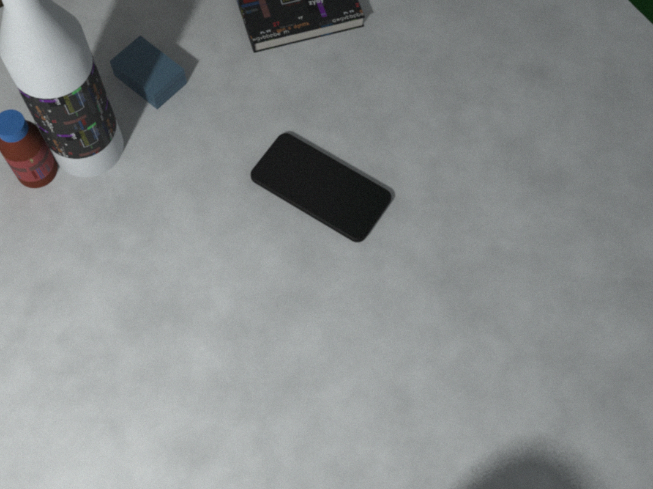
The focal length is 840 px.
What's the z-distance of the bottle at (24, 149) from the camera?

Looks like 83.4 centimetres.

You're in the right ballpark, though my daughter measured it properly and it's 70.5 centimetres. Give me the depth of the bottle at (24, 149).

That's given as 70.5 centimetres.

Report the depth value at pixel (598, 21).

85.1 centimetres.

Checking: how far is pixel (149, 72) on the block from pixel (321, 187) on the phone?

I get 19.7 centimetres.

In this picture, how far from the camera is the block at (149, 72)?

78.5 centimetres.

